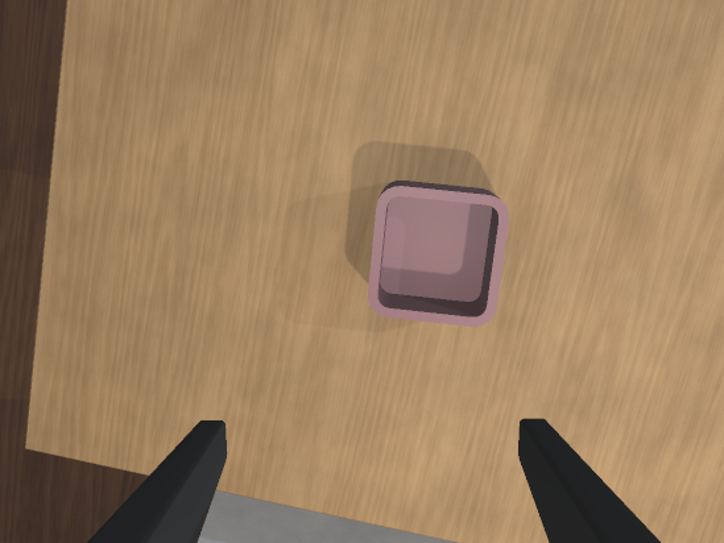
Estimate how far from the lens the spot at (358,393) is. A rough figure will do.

The depth is 0.51 meters.

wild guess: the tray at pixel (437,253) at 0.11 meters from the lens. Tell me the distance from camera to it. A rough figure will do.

The depth is 0.48 meters.

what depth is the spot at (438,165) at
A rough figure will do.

Roughly 0.46 meters.

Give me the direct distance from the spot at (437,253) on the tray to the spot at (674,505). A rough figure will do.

I get 0.28 meters.

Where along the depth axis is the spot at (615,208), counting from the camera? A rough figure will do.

Around 0.46 meters.

